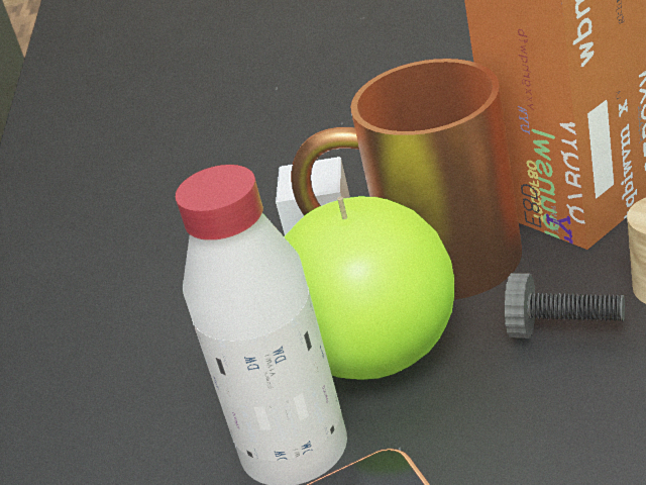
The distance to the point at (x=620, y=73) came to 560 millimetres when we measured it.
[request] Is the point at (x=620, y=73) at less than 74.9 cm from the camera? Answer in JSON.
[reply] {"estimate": true}
